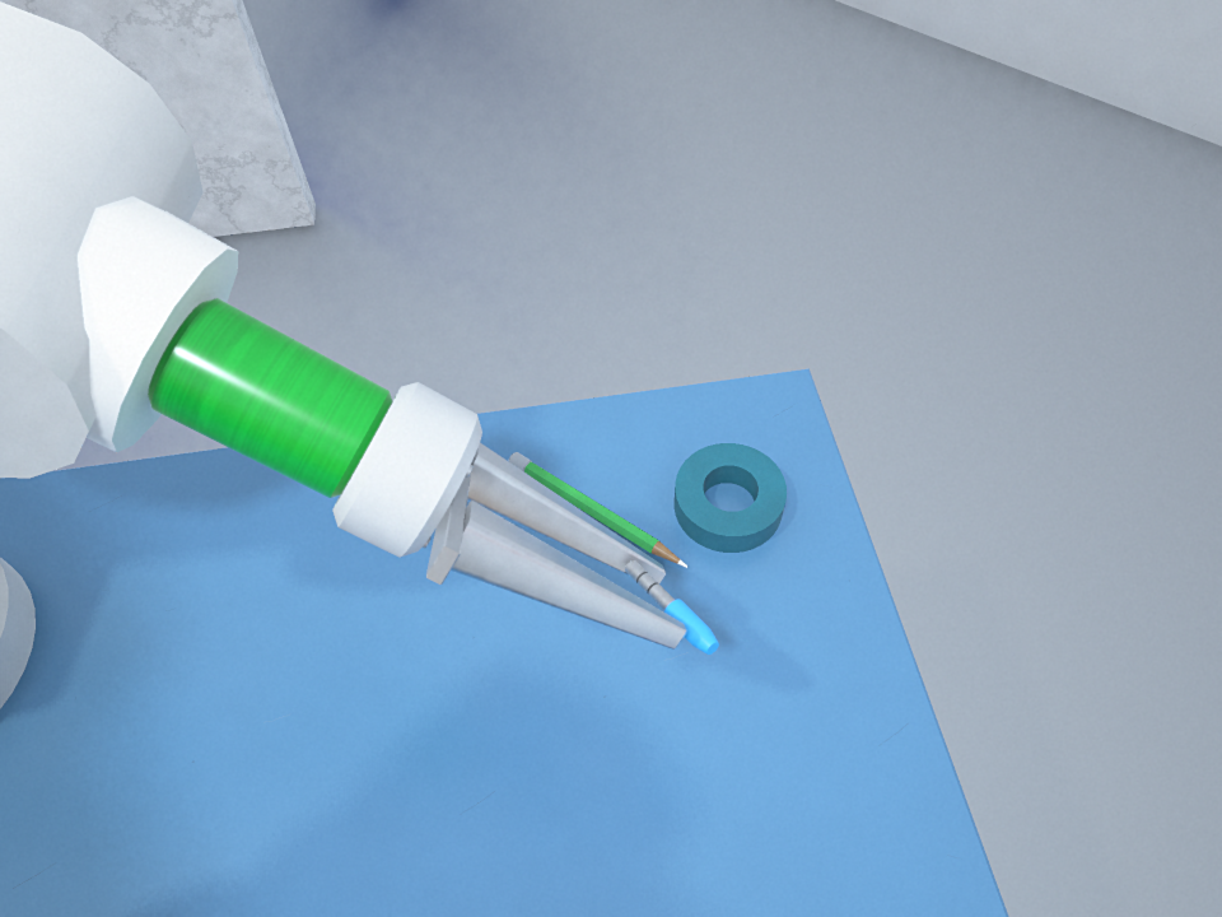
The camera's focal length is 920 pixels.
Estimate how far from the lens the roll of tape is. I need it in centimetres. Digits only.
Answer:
52
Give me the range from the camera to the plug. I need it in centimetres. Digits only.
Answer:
37.6
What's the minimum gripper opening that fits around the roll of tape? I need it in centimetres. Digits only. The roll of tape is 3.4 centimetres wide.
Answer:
3.4
